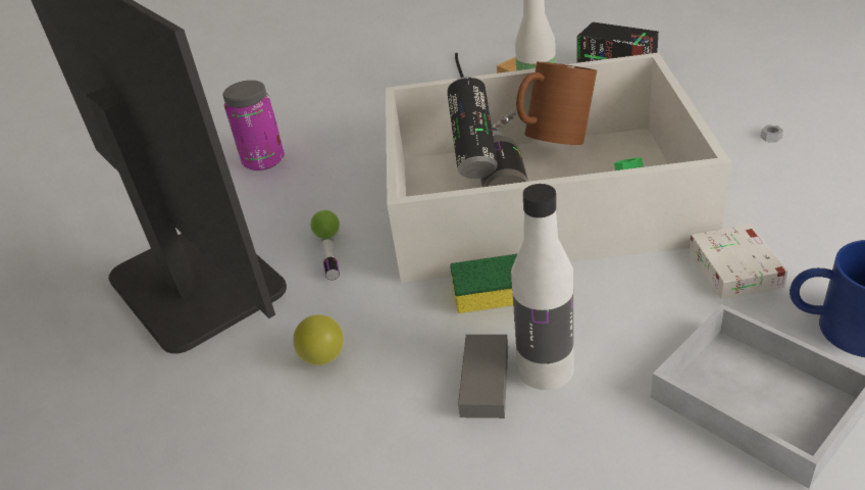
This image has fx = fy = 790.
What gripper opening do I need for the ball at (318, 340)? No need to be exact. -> 5 cm
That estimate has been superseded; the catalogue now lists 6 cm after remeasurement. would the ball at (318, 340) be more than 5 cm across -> Yes
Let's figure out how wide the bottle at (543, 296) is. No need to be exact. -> 6 cm
